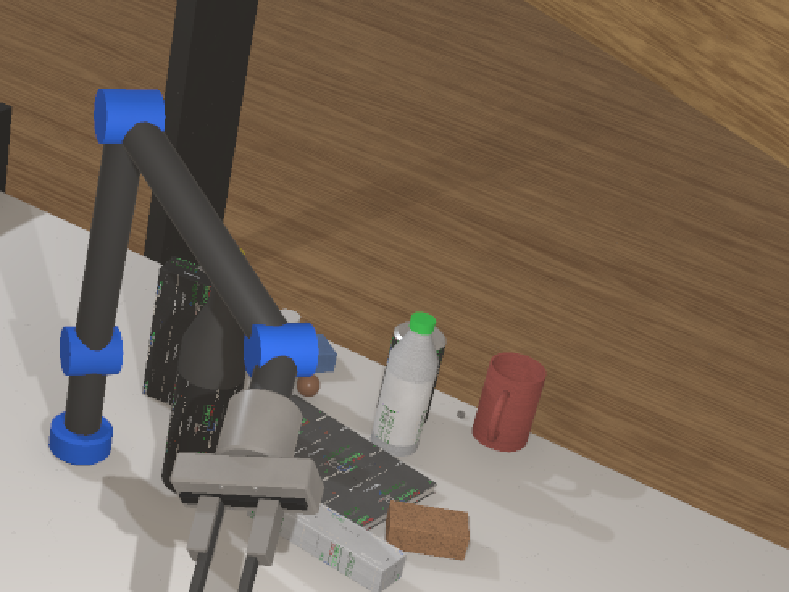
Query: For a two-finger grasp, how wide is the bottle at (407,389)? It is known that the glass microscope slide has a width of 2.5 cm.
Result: 6 cm
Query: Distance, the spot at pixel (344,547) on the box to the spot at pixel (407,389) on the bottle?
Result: 26 cm
